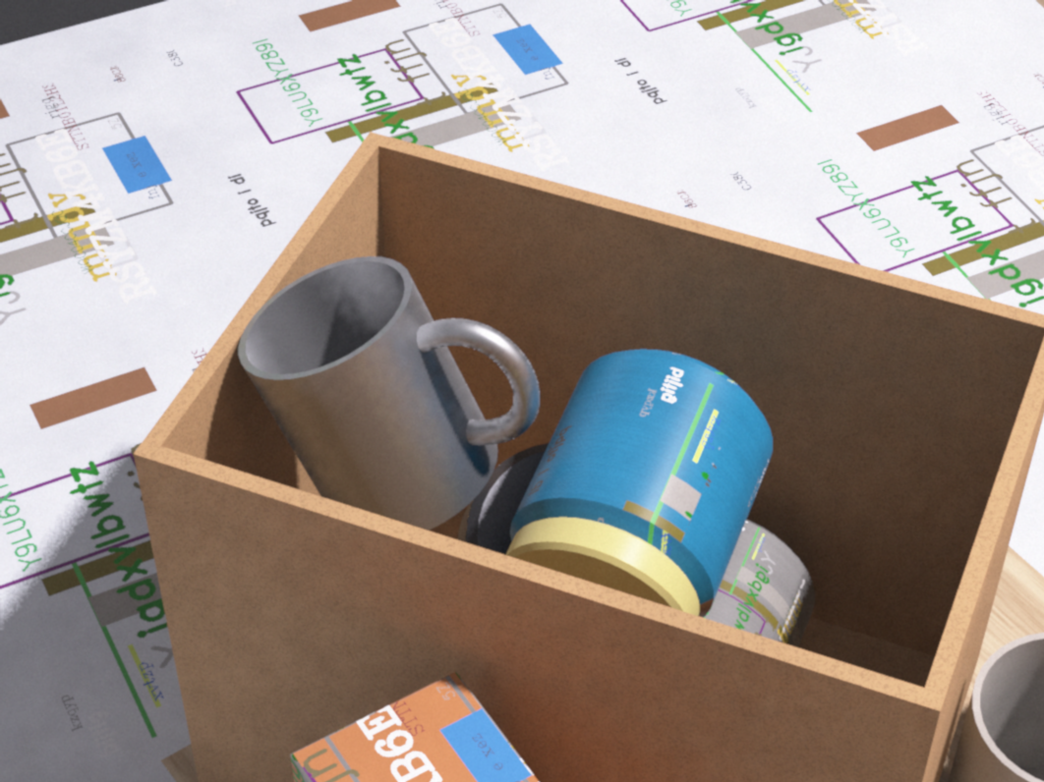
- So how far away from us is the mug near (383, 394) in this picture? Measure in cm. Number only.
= 76.7
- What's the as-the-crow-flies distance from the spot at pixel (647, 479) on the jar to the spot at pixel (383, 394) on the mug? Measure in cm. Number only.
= 10.2
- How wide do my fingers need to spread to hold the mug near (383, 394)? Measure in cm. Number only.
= 10.9
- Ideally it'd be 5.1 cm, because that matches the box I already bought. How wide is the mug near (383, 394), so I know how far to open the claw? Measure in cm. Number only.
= 10.9
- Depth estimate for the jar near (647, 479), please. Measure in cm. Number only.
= 77.1
